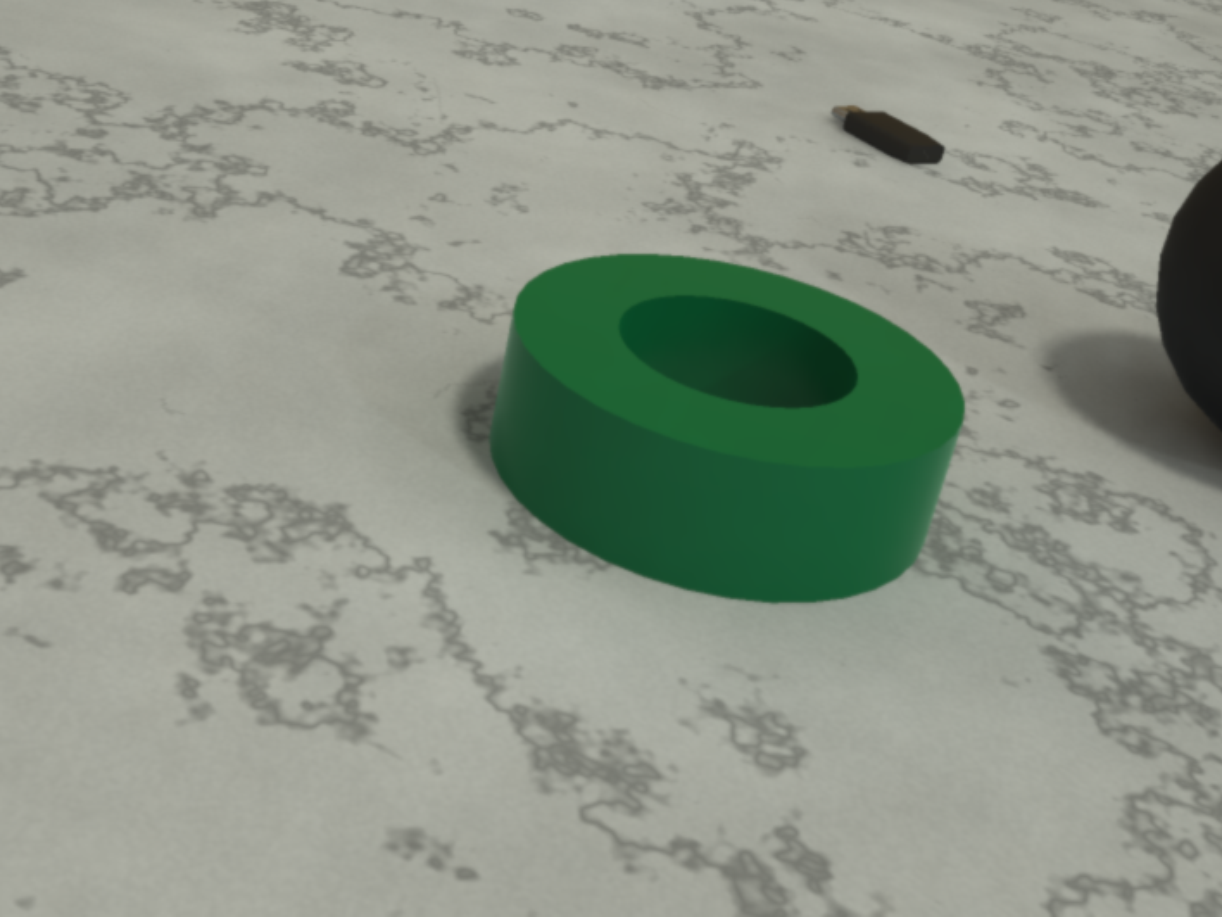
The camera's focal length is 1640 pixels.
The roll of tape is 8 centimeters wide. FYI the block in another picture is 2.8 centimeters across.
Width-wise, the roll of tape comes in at 8 centimeters.
